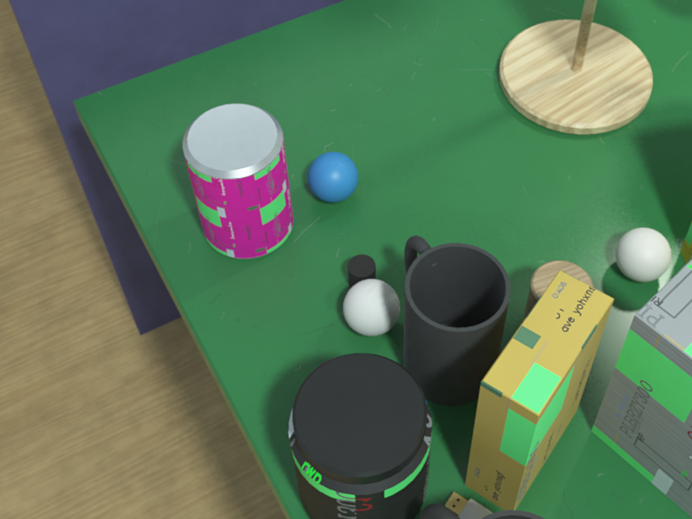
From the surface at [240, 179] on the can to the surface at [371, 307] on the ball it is 133 mm.
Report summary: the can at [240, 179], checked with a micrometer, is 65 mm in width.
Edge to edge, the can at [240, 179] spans 65 mm.
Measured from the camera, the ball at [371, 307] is 660 mm away.
